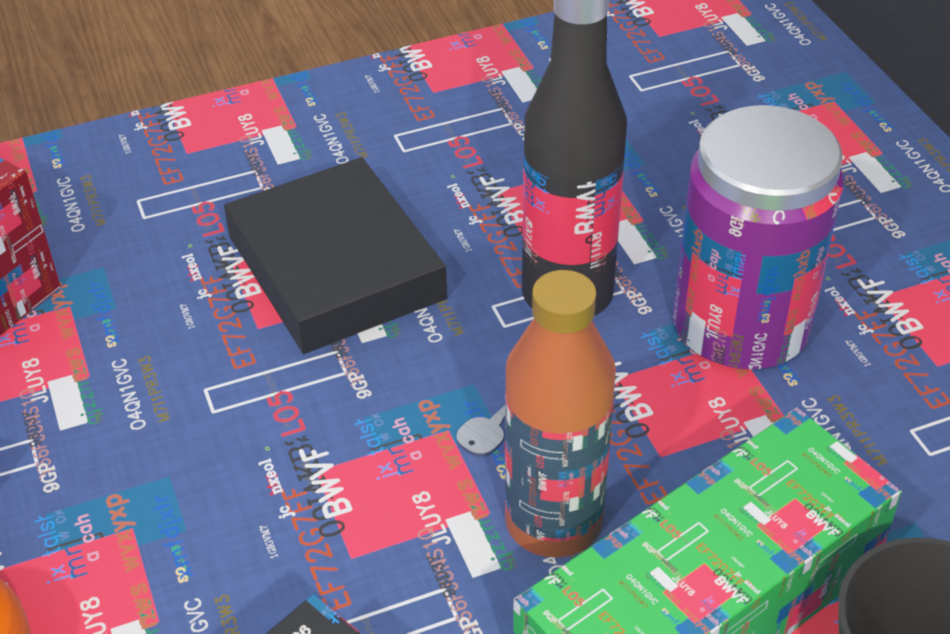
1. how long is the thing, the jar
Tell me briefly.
Approximately 15.9 cm.
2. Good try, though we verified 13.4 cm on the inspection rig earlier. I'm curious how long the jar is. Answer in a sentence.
The answer is 13.4 cm.
